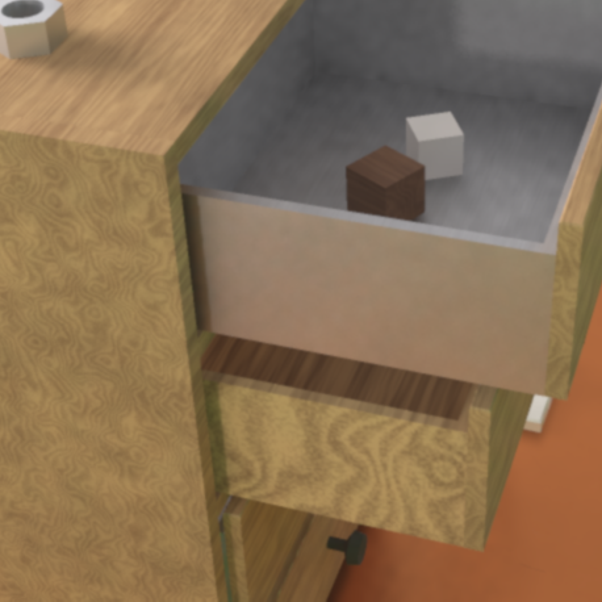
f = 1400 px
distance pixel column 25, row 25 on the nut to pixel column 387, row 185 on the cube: 227 mm
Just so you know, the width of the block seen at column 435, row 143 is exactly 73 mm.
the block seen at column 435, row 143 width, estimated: 73 mm
